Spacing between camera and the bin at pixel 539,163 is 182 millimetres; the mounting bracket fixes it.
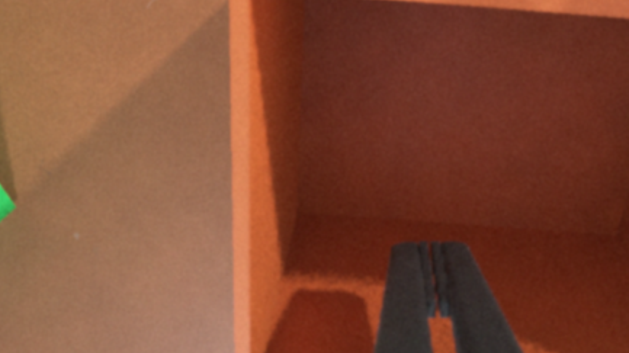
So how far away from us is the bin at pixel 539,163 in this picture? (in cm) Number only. 18.2
